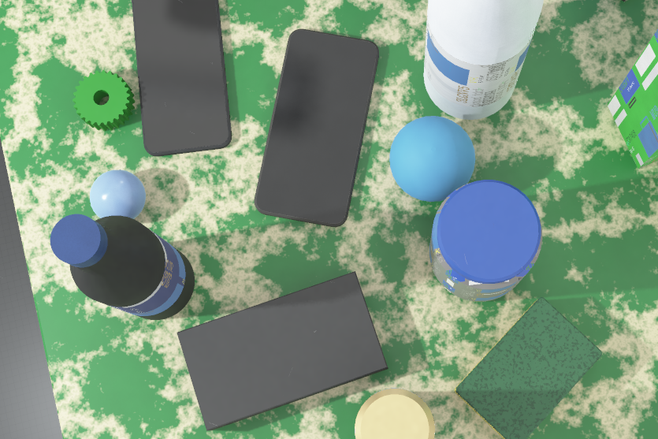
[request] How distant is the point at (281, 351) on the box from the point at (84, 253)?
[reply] The straight-line distance between the point at (281, 351) on the box and the point at (84, 253) is 23.1 cm.
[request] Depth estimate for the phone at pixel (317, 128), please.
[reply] The z-distance from the camera to the phone at pixel (317, 128) is 92.3 cm.
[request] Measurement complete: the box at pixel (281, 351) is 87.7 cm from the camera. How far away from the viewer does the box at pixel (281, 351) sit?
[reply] The box at pixel (281, 351) has a depth from the camera of 87.7 cm.
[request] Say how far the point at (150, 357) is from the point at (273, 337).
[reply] From the point at (150, 357) to the point at (273, 337) it is 10.4 cm.
